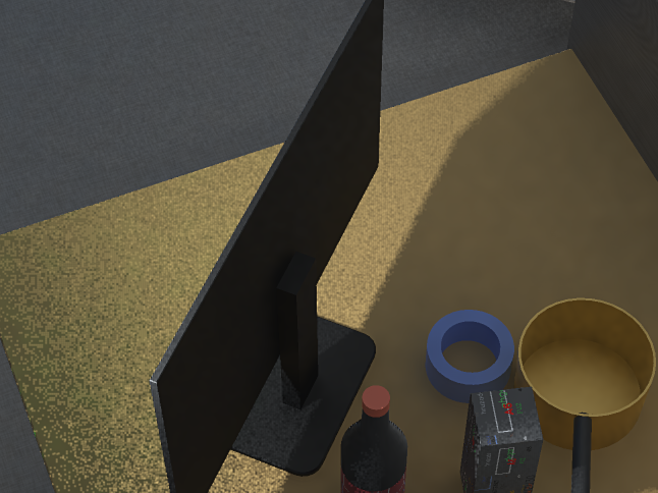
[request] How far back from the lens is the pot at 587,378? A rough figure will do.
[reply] 2.2 m
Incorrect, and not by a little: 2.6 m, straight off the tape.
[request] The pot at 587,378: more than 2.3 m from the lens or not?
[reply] yes
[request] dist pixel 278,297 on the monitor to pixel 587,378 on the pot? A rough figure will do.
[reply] 0.6 m
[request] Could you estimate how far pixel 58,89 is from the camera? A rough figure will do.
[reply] 4.2 m
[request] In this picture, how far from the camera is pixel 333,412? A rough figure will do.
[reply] 2.6 m
